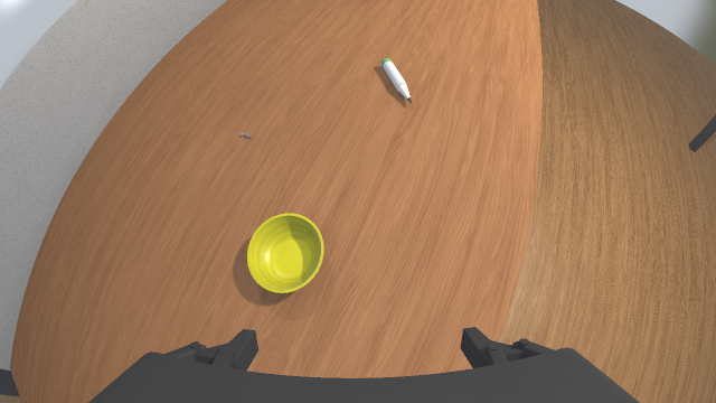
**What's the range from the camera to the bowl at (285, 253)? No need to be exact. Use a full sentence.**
The range from the camera to the bowl at (285, 253) is 33 cm.

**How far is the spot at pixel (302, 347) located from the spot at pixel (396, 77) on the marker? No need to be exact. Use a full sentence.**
In the real scene, the spot at pixel (396, 77) on the marker and the spot at pixel (302, 347) are separated by 39 cm, point to point.

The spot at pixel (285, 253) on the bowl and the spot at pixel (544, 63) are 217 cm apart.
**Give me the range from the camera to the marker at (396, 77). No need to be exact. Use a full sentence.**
The camera is separated from the marker at (396, 77) by 42 cm.

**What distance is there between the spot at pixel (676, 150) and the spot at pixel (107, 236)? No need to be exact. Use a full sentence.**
The spot at pixel (676, 150) and the spot at pixel (107, 236) are 291 cm apart.

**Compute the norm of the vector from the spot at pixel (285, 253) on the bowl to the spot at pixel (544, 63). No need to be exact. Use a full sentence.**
A straight line from the spot at pixel (285, 253) on the bowl to the spot at pixel (544, 63) would be 217 cm long.

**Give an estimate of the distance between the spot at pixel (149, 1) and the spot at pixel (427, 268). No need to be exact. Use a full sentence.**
A straight line from the spot at pixel (149, 1) to the spot at pixel (427, 268) would be 94 cm long.

